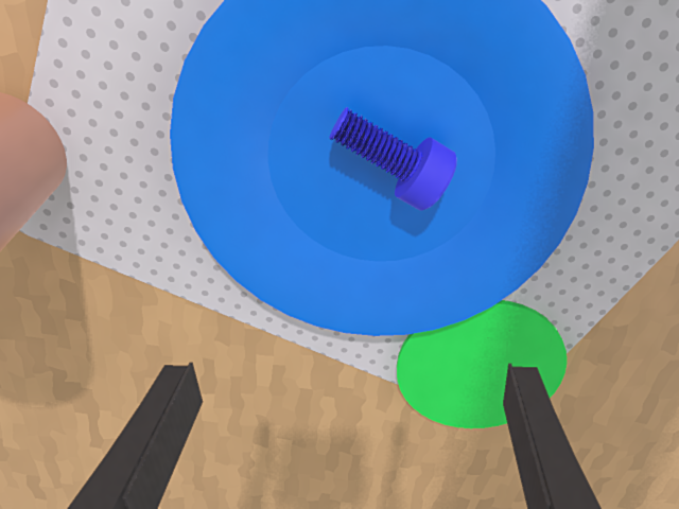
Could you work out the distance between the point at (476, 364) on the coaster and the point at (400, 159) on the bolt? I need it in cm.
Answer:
14.9cm
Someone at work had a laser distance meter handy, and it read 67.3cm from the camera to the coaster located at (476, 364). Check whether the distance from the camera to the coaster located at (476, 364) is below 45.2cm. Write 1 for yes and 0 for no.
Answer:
0
